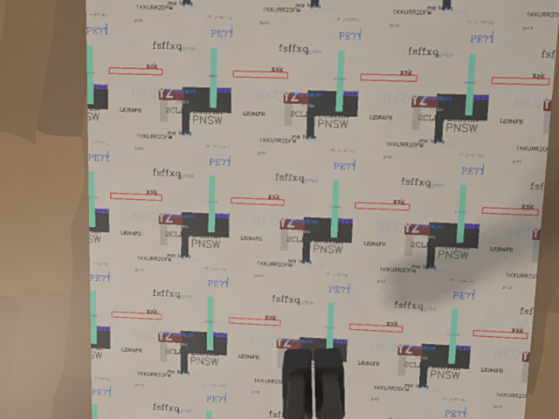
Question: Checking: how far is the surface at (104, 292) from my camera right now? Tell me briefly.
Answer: In camera coordinates, the surface at (104, 292) has a depth of 20.9 cm.

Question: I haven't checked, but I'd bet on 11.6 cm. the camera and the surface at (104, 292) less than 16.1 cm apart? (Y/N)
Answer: N

